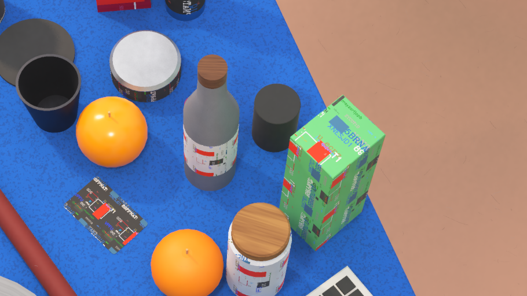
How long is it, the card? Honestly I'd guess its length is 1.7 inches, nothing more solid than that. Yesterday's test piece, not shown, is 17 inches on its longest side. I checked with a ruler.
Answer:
Looks like 3.3 inches.
